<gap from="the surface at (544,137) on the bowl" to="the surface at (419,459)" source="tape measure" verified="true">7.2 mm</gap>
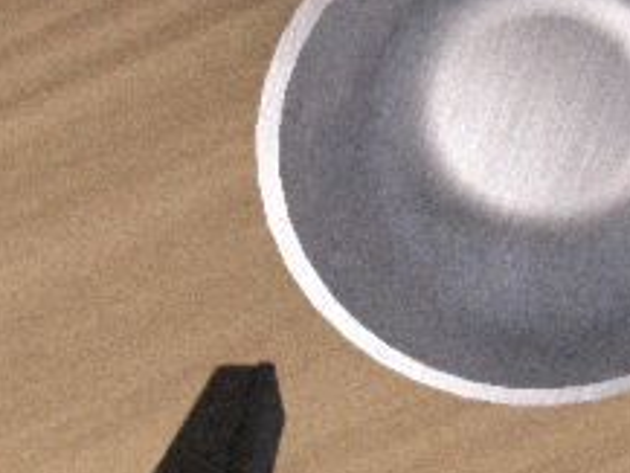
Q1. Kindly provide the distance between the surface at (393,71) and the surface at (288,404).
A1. 7.1 cm

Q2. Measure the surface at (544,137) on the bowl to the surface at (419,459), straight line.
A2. About 7.2 cm, going by the photo. Is 7.2 mm a typo?

